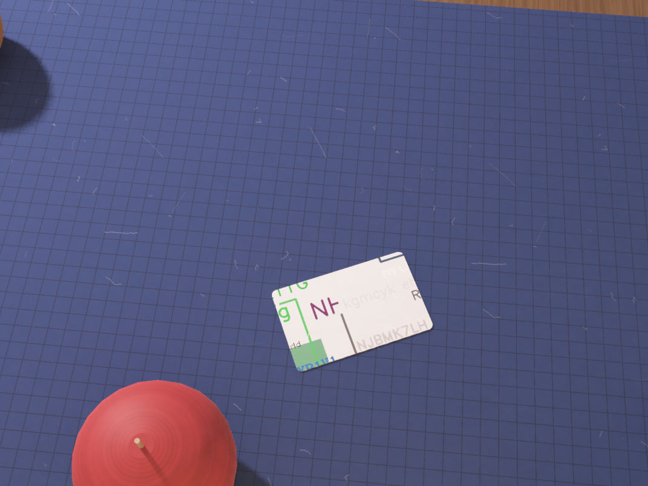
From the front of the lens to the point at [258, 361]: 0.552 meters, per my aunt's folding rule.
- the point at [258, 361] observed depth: 0.552 meters
